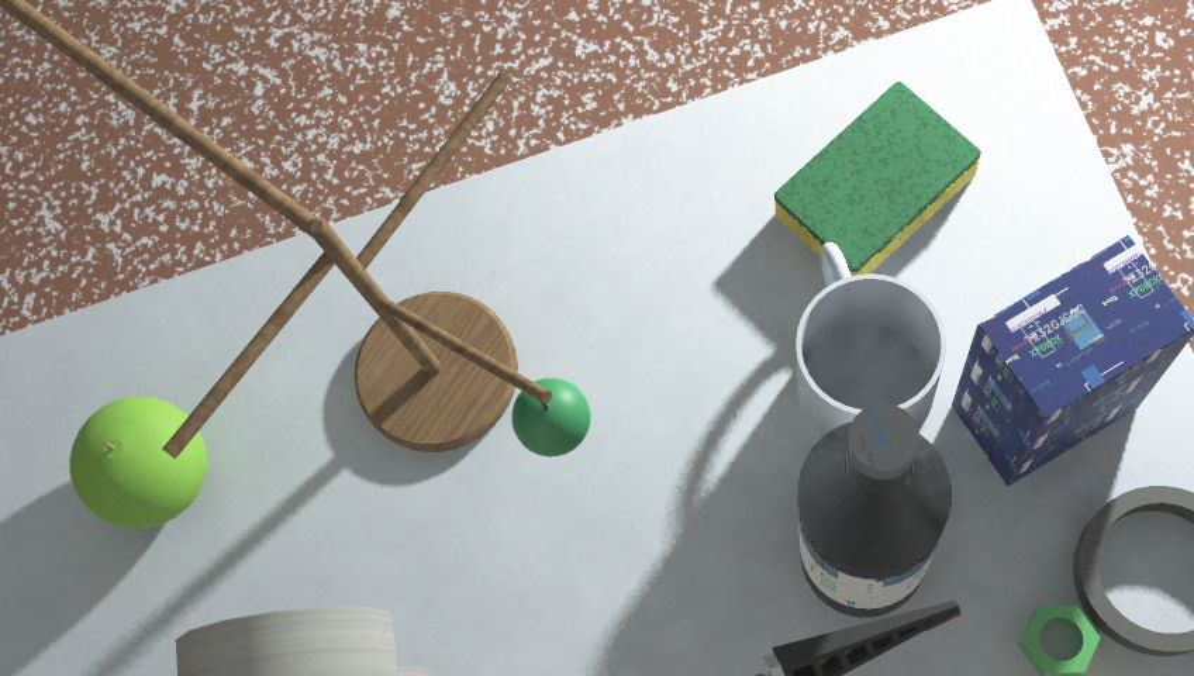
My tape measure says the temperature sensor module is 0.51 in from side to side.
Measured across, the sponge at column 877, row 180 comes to 3.1 in.
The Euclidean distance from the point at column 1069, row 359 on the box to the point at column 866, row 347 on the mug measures 7.7 in.
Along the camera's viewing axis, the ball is 32.1 in out.
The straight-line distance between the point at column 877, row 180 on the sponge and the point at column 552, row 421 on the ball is 11.8 in.
